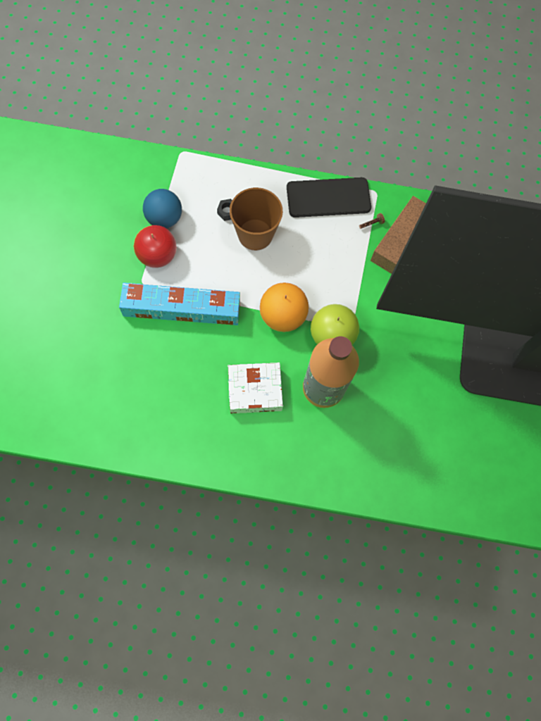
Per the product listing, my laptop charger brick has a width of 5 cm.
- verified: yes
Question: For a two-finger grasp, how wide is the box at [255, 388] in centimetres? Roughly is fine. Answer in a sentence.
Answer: The width of the box at [255, 388] is 8 cm.

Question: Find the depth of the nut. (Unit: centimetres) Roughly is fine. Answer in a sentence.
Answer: The nut has a depth from the camera of 118 cm.

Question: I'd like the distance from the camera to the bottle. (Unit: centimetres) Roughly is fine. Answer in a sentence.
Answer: Relative to the camera, the bottle sits at a depth of 95 cm.

